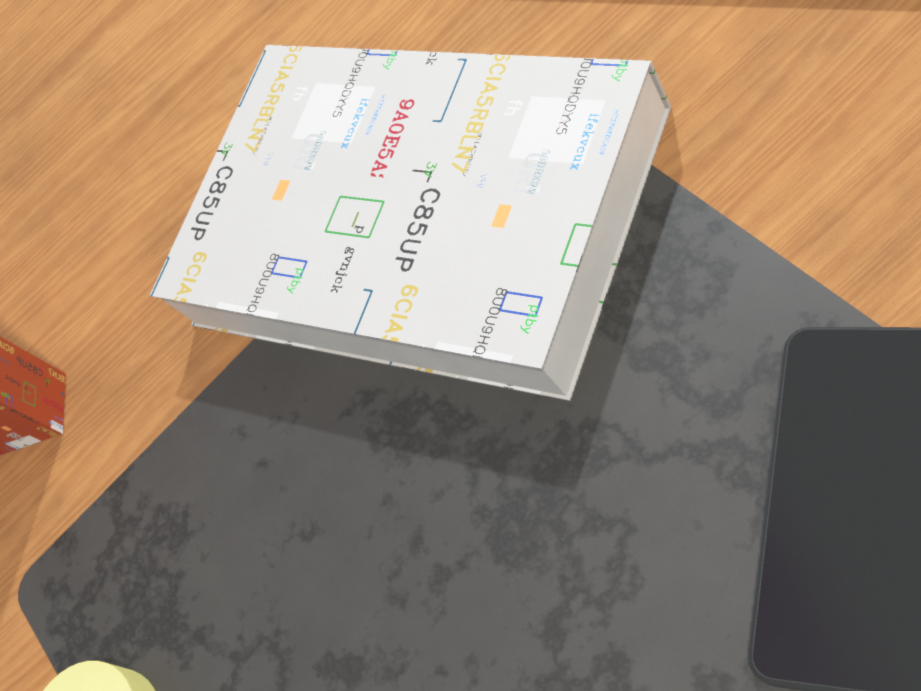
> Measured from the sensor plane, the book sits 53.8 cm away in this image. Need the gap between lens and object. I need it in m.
0.538 m
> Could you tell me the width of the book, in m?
0.158 m
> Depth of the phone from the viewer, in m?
0.432 m
